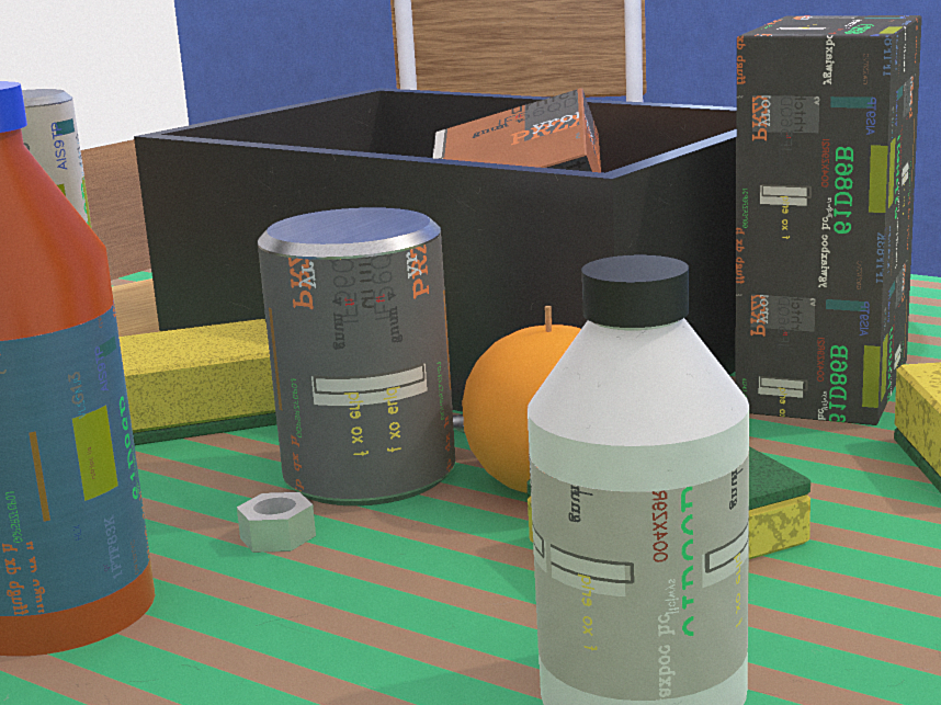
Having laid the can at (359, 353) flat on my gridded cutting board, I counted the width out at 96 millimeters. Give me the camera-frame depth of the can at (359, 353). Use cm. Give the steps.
Physical size = 9.6 cm (given)
Edge pixels: (270, 364), (447, 348)
Size in the image = sqrt((447 - 270)^2 + (364 - 348)^2) = 178 px
Focal length: about 1420 px
Depth = focal length * physical size / size in the image = 1420 * 9.6 / 178 = 76.6 cm
